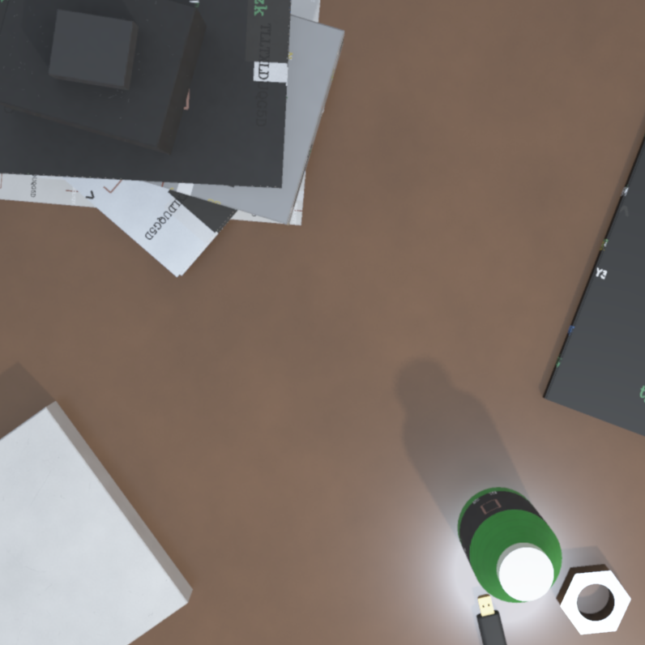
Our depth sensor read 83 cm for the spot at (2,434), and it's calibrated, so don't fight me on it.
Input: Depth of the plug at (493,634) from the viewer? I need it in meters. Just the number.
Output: 0.827
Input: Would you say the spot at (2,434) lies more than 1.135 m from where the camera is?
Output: No
